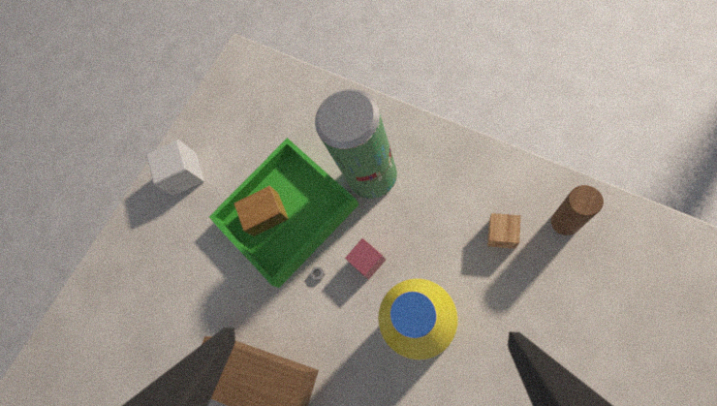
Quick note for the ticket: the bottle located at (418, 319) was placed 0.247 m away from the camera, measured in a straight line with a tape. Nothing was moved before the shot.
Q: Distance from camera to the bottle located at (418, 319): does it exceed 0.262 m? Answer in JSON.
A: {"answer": false}
